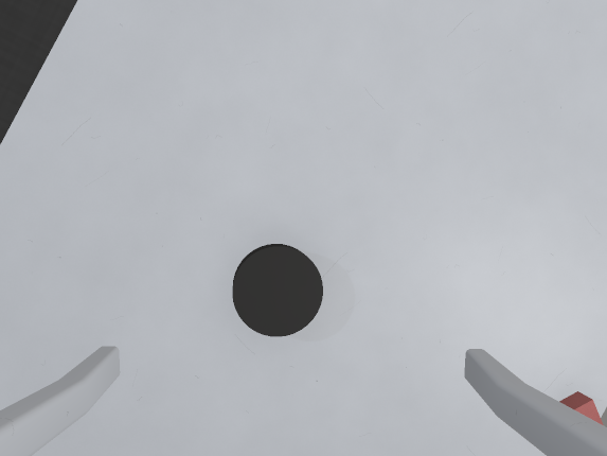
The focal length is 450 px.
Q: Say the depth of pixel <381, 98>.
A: The scene depth at pixel <381, 98> is 289 mm.
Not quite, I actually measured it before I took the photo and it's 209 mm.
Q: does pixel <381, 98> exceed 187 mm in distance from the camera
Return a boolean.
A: true
